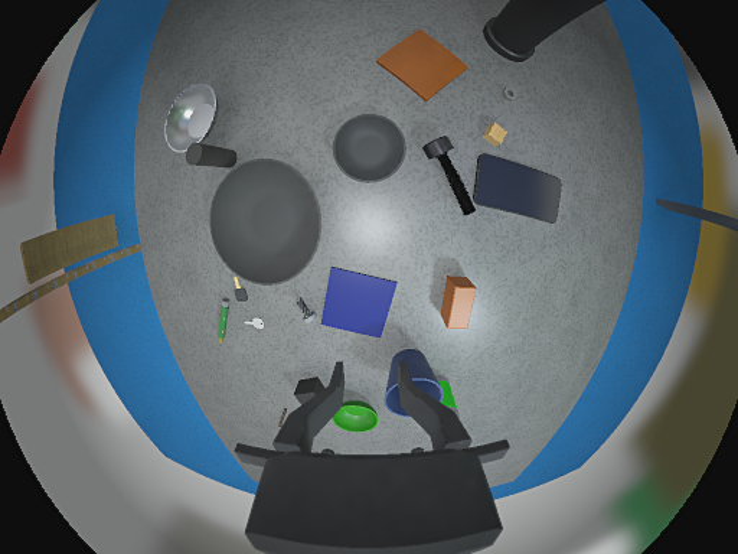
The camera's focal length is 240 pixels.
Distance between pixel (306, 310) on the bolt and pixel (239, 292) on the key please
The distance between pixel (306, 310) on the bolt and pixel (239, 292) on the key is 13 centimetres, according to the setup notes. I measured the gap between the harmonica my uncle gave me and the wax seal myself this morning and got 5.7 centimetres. 13 centimetres
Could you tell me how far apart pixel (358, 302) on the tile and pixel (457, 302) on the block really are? around 15.1 centimetres
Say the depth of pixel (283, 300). around 38.7 centimetres
